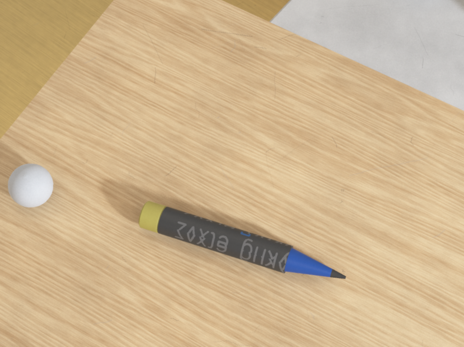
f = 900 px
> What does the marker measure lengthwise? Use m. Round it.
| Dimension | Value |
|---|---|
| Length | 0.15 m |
0.15 m
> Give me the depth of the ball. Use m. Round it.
Approx. 0.63 m
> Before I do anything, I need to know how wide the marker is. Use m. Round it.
Approx. 0.02 m
